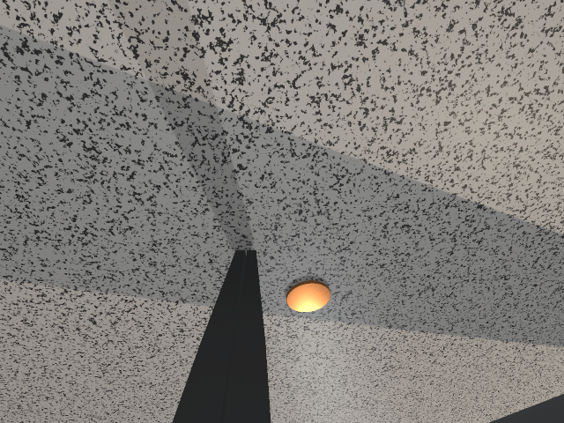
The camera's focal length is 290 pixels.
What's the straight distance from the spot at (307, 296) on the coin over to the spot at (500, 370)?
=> Approximately 19.2 cm
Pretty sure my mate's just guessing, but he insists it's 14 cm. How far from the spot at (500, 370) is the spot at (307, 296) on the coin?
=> Approximately 19.2 cm
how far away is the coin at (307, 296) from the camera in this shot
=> Approximately 14.7 cm
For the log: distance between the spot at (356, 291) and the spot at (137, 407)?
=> Approximately 17.3 cm
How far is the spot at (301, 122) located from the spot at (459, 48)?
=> Approximately 5.2 cm
